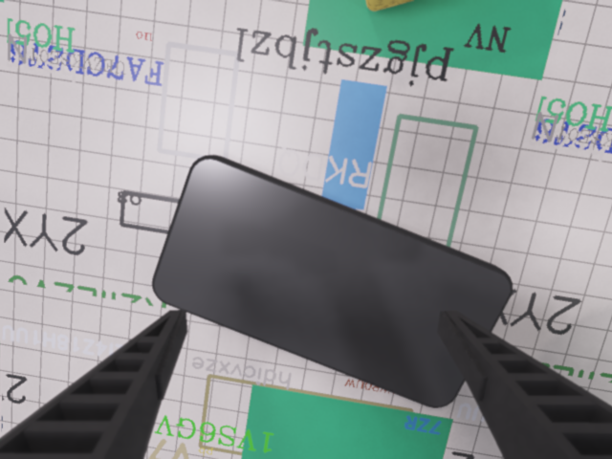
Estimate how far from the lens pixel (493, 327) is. 18.8 centimeters.
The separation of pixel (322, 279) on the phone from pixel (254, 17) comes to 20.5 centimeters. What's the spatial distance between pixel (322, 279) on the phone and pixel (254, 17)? 20.5 centimeters.
